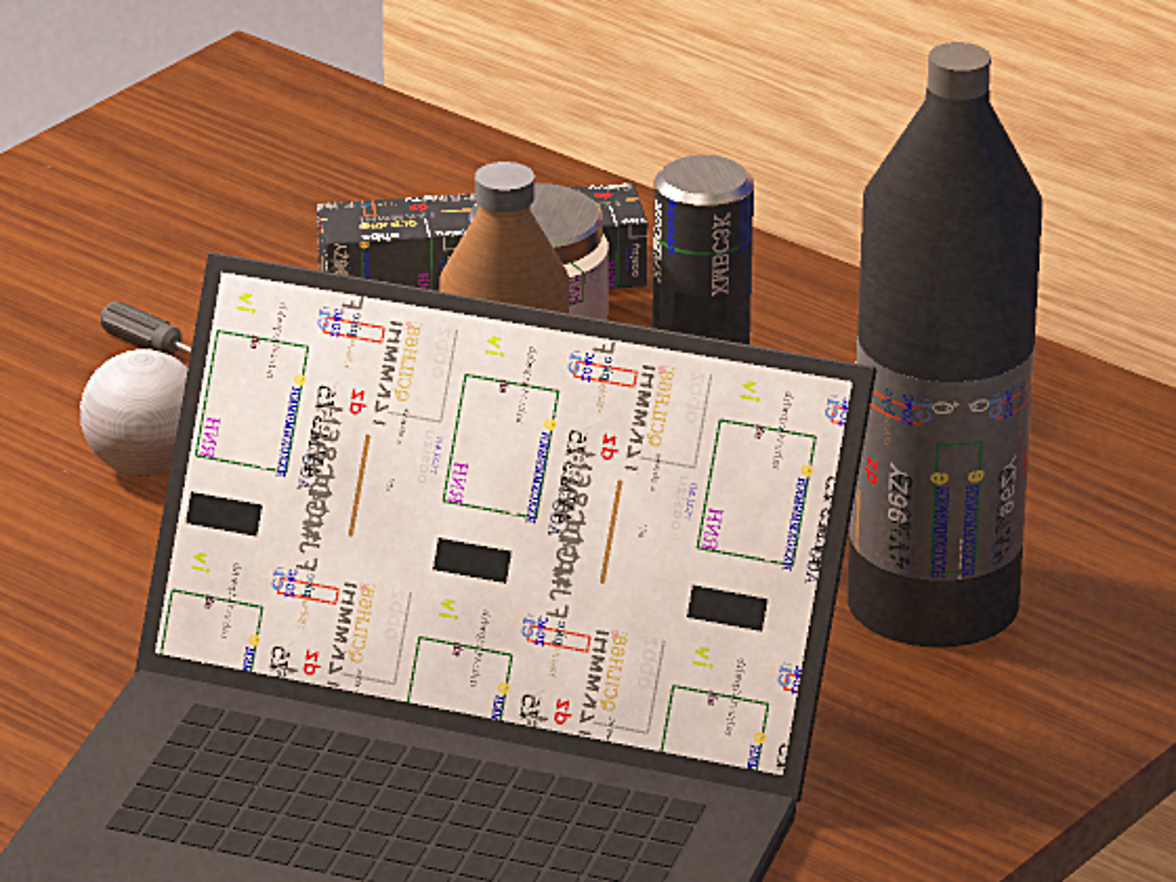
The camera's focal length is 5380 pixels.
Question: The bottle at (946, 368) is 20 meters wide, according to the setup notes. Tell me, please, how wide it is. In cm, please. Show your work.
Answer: 20 meters can't be right, so I'll go by the picture.
Distance ≈ 264.8 cm
Opposite edges: (857, 339), (1033, 349)
Size in pixels = √((1033 - 857)² + (349 - 339)²) = 176 px
Physical size = distance · size in pixels / focal length = 264.8 · 176 / 5380 = 8.7 cm
